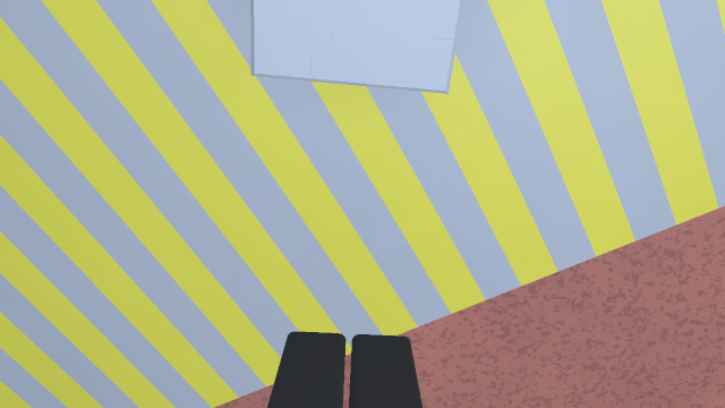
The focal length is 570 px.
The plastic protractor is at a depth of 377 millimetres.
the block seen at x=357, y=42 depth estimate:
147 millimetres
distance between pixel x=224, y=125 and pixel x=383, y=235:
77 millimetres
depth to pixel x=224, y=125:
215 millimetres
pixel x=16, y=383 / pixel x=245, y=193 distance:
166 millimetres
